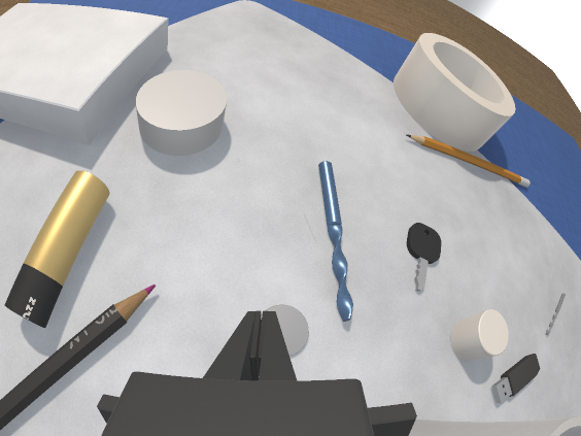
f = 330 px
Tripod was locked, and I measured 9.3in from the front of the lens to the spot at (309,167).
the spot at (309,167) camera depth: 9.3in
